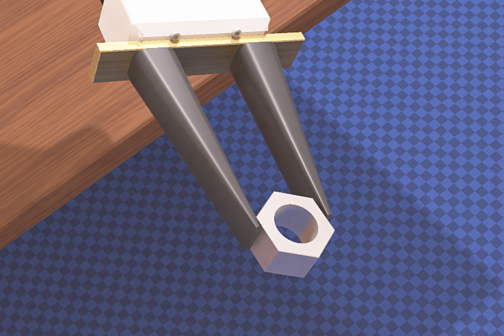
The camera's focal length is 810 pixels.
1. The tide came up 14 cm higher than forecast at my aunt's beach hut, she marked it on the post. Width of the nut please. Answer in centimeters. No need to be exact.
3 cm
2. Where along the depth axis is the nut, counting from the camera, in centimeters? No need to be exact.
37 cm
